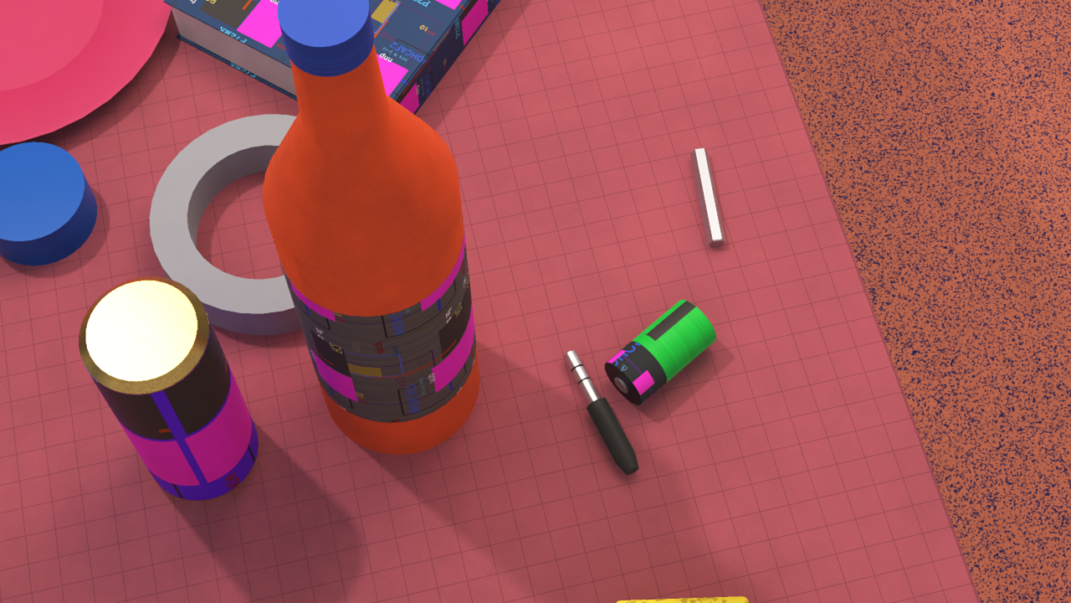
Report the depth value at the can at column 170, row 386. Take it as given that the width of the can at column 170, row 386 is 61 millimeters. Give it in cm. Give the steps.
Real span = 6.1 cm (your figure)
Endpoints: (114, 413), (228, 364)
Span in the image = √((228 − 114)² + (413 − 364)²) = 124 px
Focal length ≈ 1690 px
Depth = focal length × real span / span in the image = 1690 × 6.1 / 124 = 83.1 cm
